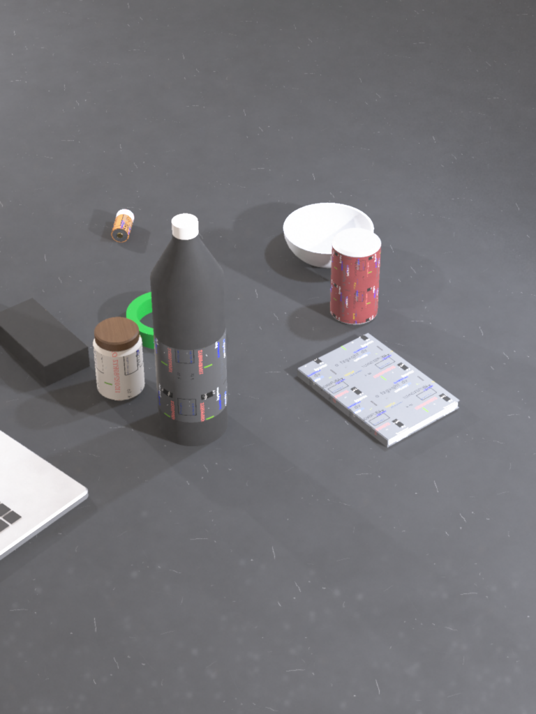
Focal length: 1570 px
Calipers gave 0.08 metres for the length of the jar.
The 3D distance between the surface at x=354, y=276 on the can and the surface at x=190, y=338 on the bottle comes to 0.25 metres.
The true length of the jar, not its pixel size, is 0.08 metres.
